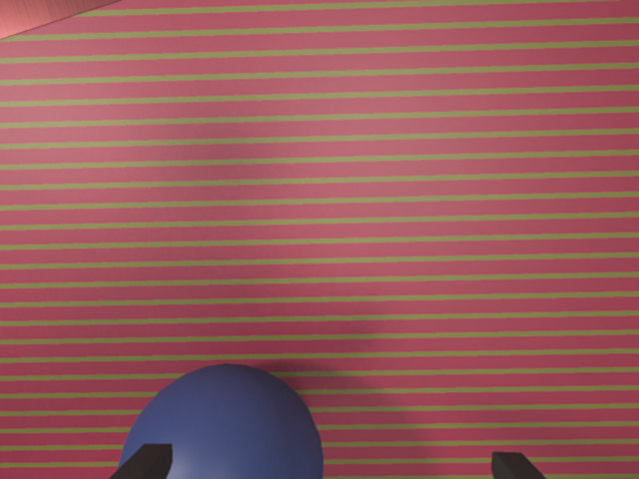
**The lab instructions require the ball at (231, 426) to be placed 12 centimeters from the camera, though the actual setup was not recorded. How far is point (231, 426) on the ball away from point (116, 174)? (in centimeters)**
11.5 centimeters

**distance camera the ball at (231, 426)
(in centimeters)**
14.6 centimeters

